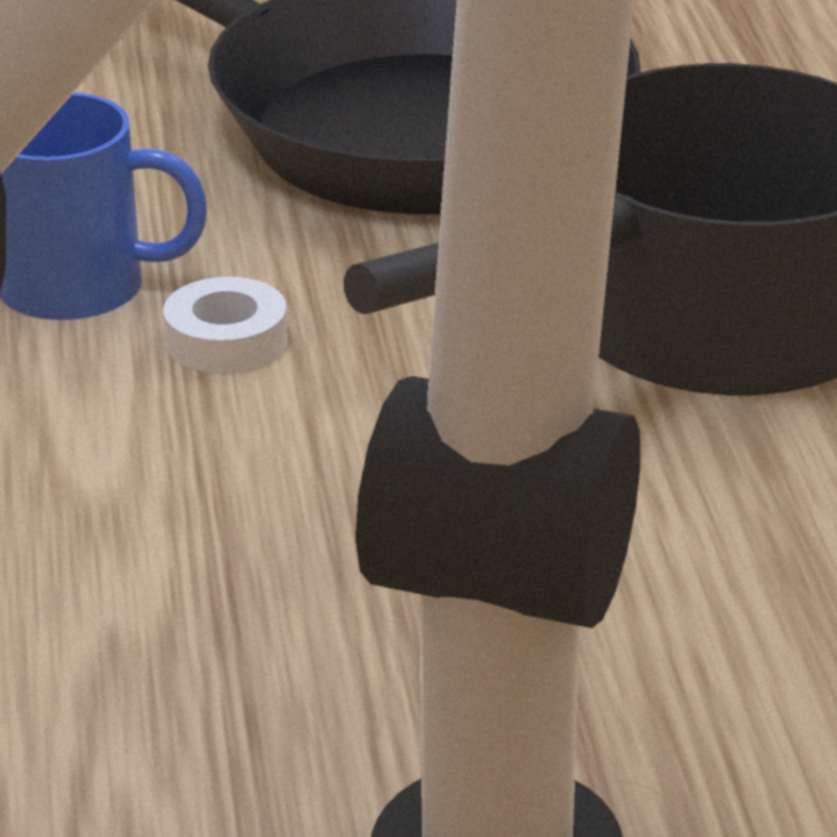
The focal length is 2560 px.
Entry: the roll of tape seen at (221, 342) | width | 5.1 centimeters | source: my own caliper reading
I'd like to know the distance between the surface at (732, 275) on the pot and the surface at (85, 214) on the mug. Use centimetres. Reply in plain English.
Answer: It comes to 27.9 centimeters.
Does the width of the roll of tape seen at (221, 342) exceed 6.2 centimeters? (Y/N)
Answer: N
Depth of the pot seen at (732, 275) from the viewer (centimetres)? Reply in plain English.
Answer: The camera is 104.6 centimeters from the pot seen at (732, 275).
